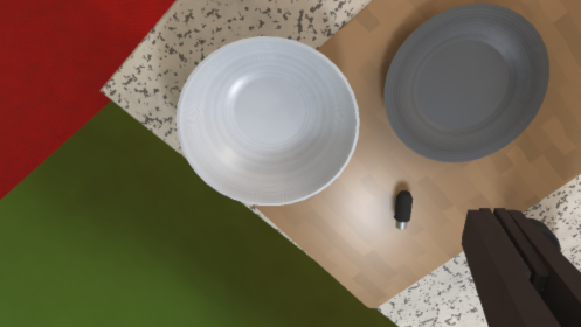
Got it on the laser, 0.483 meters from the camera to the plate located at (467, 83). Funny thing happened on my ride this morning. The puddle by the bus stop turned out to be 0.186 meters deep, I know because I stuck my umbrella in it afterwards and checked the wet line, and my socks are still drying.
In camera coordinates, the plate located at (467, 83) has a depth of 0.483 meters.
